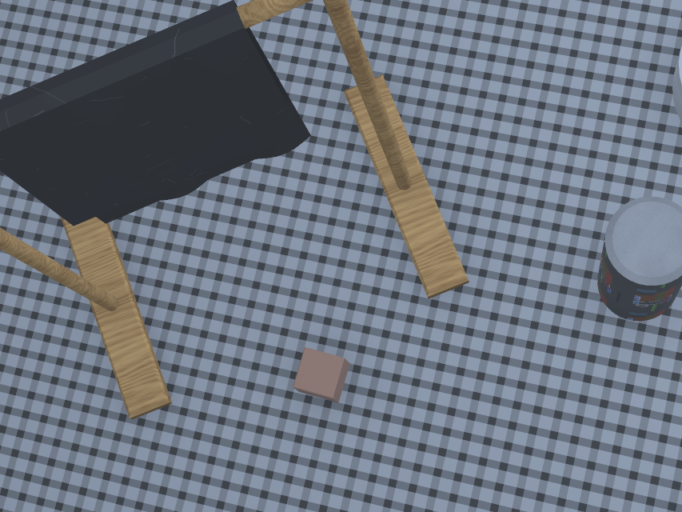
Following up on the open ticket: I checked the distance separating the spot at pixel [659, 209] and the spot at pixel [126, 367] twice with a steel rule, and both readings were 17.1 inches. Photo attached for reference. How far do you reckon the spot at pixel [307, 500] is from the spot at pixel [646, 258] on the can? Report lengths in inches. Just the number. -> 13
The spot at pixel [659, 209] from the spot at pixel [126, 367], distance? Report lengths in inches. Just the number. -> 17.1
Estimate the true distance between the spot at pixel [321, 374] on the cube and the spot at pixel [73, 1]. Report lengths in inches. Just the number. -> 15.6
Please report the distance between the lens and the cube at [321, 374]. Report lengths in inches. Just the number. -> 41.7
